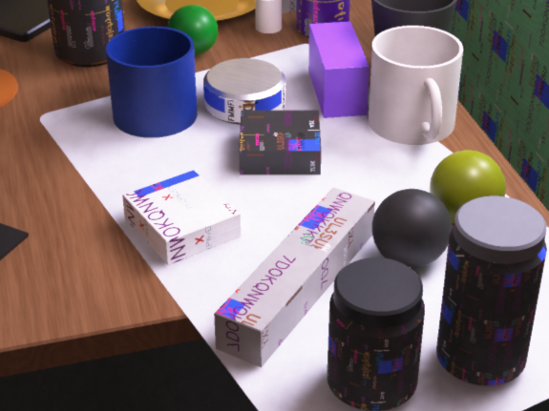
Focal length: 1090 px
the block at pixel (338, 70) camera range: 1085 mm
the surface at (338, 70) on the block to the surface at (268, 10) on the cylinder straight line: 203 mm
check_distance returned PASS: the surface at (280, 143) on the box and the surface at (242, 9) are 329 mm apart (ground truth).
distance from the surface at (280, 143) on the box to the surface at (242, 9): 329 mm
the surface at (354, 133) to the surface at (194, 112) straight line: 166 mm
